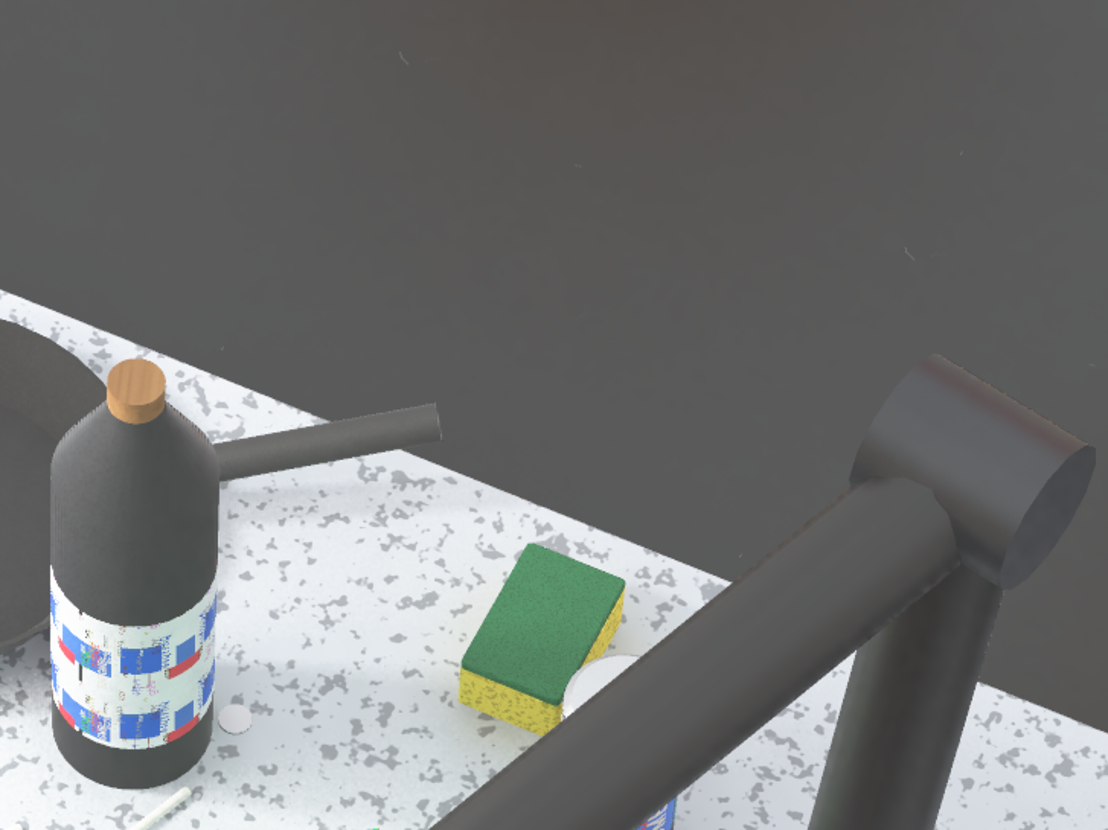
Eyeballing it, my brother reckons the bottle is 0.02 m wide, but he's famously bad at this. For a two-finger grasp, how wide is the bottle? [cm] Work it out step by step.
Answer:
Depth ≈ 368.0 cm
Opposite edges: (51, 574), (217, 574)
Size in pixels = 217 − 51 = 166 px
Focal length ≈ 7020 px
True size = depth × size in pixels ÷ focal length = 368.0 × 166 ÷ 7020 = 8.7 cm
